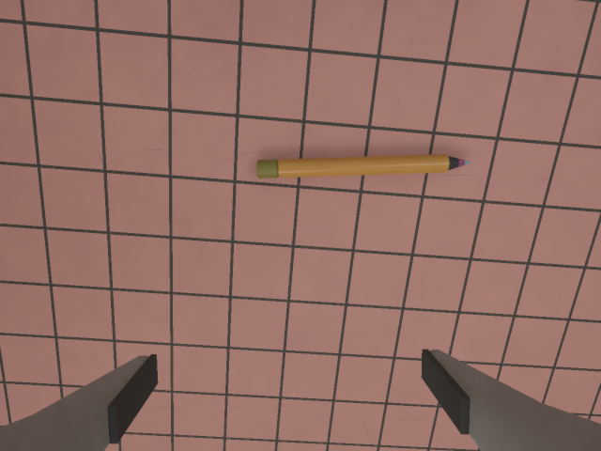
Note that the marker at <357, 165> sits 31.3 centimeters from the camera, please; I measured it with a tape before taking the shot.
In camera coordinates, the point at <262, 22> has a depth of 29.6 centimeters.
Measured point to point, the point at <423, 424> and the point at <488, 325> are 12.3 centimeters apart.
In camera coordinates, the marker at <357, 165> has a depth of 31.3 centimeters.
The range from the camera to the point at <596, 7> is 29.8 centimeters.
